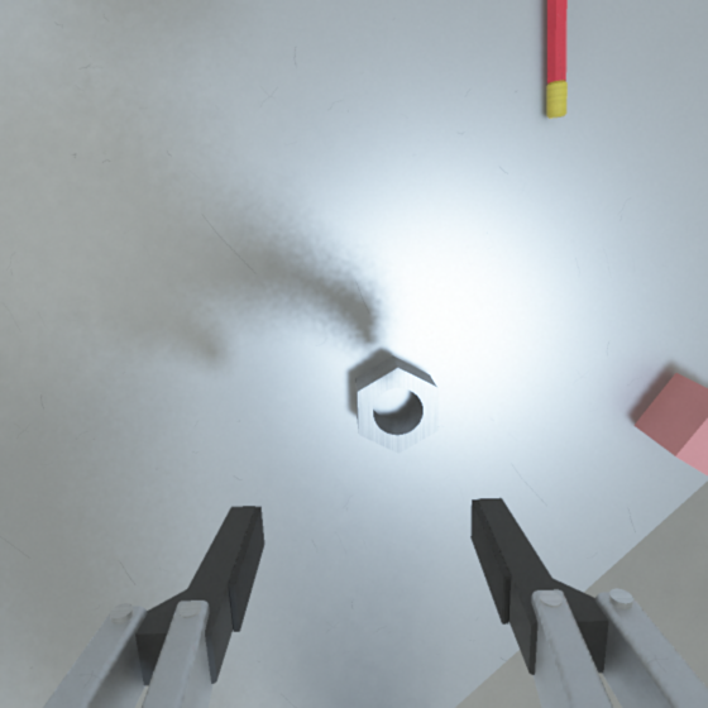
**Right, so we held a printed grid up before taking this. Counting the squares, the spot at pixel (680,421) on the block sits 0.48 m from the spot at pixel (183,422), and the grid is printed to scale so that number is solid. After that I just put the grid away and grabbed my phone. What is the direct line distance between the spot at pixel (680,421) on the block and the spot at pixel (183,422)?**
0.48 m

